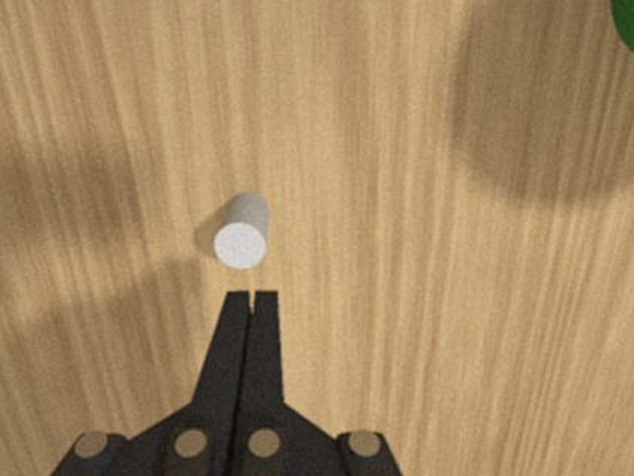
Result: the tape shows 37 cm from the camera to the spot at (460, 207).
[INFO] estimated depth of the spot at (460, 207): 37 cm.
